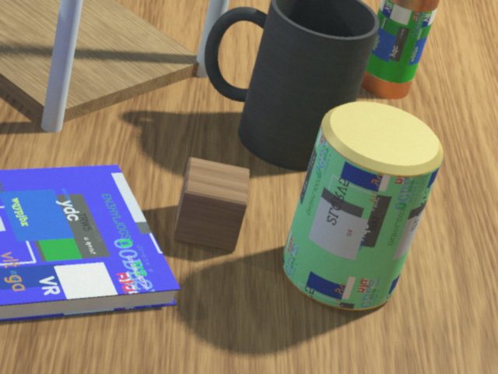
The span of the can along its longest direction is 12.6 cm.
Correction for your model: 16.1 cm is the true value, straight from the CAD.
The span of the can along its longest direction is 16.1 cm.
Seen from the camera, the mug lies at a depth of 111.8 cm.
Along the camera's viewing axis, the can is 96.3 cm out.
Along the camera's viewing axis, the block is 102.7 cm out.
